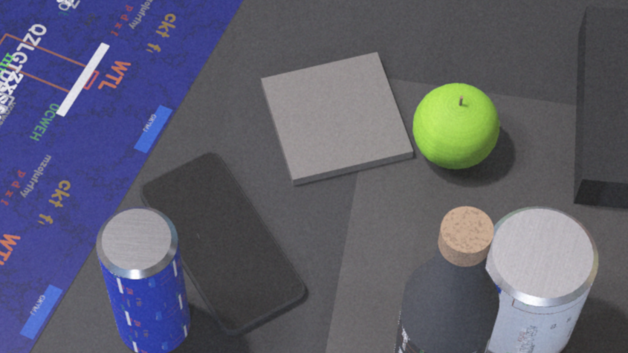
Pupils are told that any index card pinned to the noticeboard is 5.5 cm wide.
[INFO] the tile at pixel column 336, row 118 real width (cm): 9.6
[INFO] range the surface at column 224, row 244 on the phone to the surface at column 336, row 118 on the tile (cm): 13.8
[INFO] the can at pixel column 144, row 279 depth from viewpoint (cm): 91.1
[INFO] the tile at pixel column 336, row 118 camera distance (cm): 110.3
